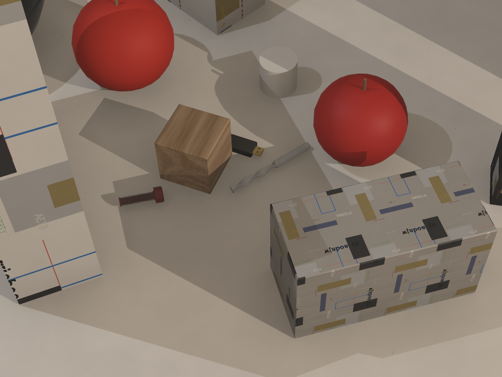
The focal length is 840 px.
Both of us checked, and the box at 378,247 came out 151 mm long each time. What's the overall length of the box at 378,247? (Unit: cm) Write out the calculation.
Physical size = 15.1 cm, as given
No estimate is needed, so the answer is 15.1 cm.
